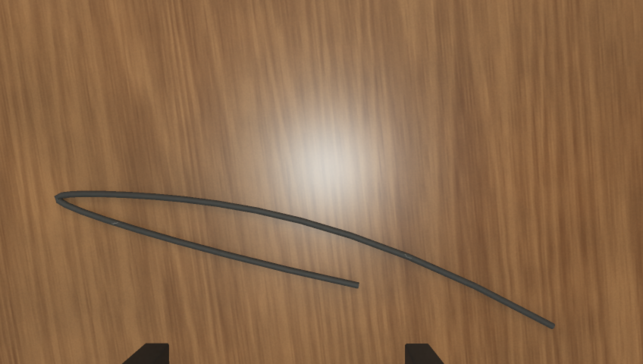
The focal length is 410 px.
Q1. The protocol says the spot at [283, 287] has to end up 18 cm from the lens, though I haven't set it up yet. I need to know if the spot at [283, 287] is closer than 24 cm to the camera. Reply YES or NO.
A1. YES.

